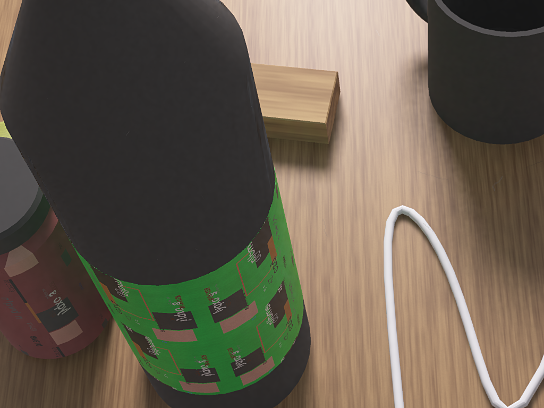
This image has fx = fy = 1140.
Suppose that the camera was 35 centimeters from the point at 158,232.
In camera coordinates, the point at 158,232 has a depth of 35 centimeters.
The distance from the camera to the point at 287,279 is 44 centimeters.
